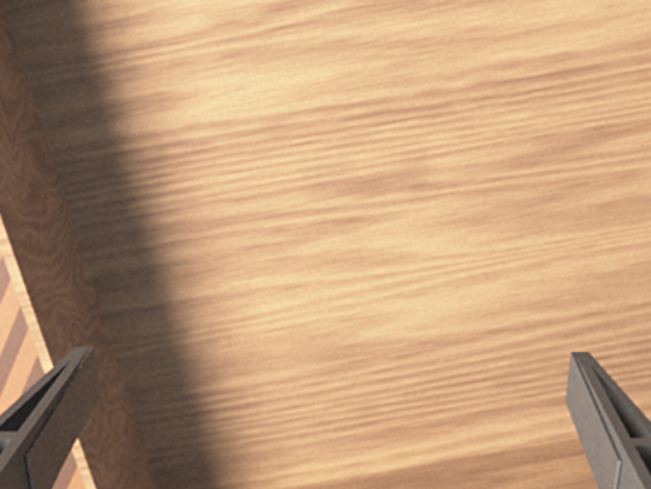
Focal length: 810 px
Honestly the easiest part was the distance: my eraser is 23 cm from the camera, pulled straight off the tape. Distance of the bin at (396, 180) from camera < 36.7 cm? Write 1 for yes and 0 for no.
1
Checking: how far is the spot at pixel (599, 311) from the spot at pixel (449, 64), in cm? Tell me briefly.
Roughly 11.4 cm.
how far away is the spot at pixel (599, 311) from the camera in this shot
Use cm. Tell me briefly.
31.4 cm.
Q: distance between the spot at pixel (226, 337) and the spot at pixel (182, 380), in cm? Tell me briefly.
Just about 2.7 cm.
